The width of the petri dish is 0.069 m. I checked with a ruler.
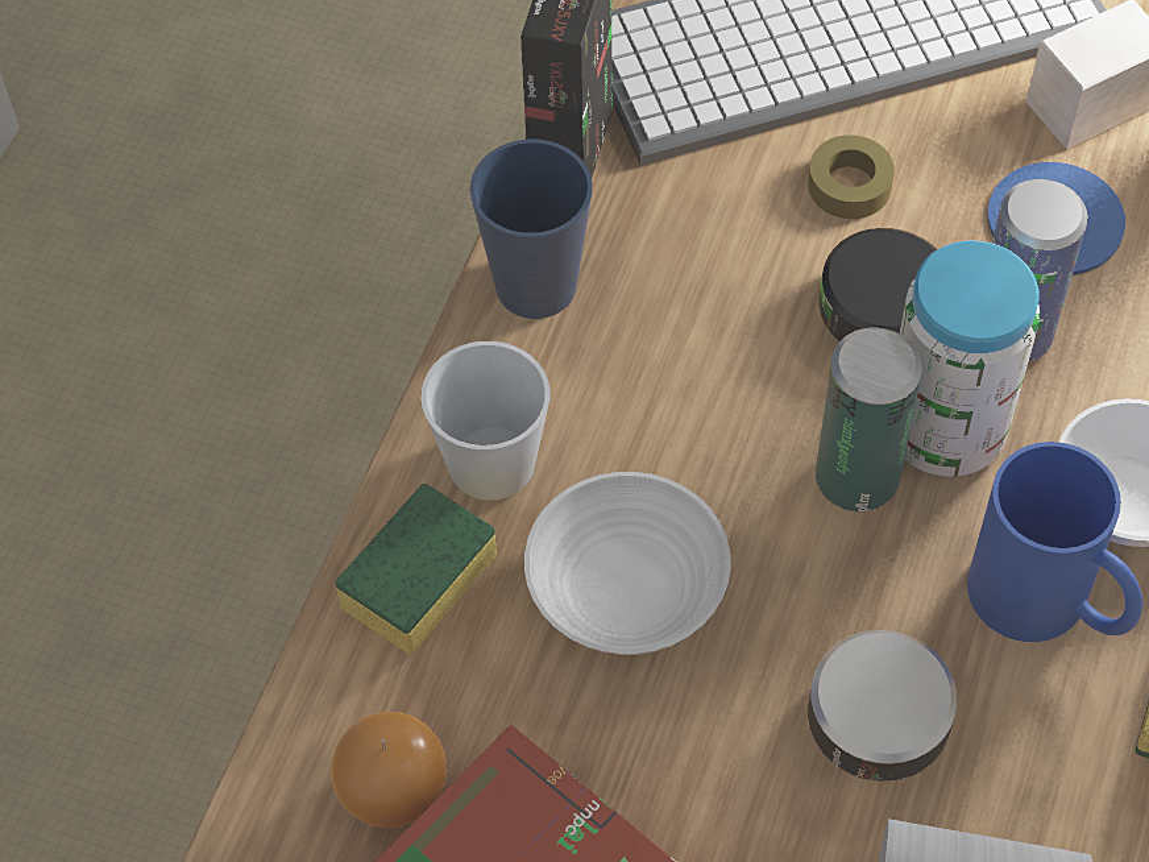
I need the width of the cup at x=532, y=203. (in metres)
0.07 m
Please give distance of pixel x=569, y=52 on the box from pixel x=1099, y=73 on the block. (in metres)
0.37 m
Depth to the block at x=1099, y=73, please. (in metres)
1.55 m
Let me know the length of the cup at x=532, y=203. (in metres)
0.12 m
